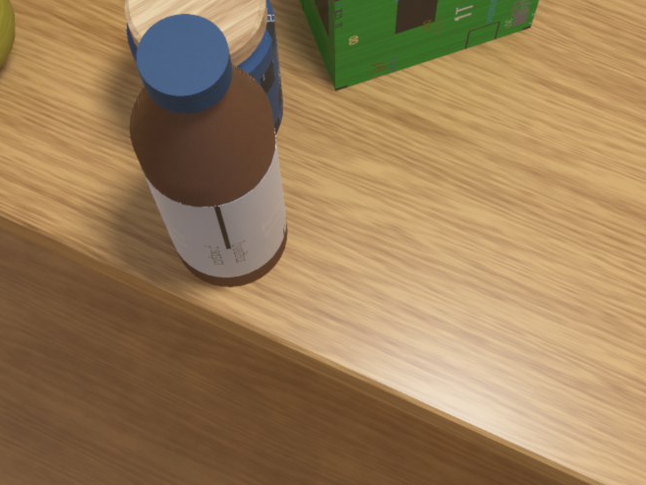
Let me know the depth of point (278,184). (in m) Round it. 0.45 meters.
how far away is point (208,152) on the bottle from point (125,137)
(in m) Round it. 0.16 meters.
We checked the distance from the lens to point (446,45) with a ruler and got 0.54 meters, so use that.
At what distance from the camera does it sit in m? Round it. 0.54 meters.
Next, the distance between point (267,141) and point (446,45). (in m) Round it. 0.17 meters.
